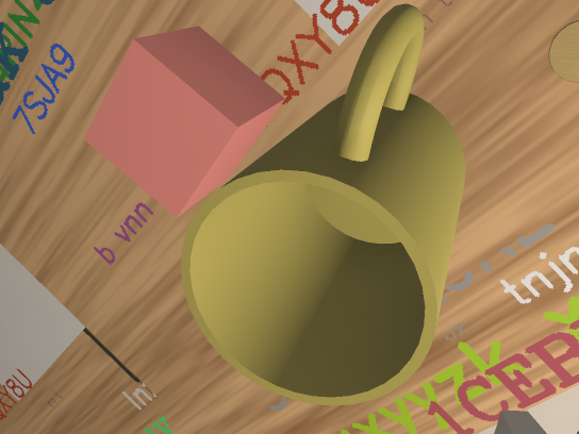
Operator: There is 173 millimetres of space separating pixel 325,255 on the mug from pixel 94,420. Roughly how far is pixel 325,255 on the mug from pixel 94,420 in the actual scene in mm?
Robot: 173 millimetres
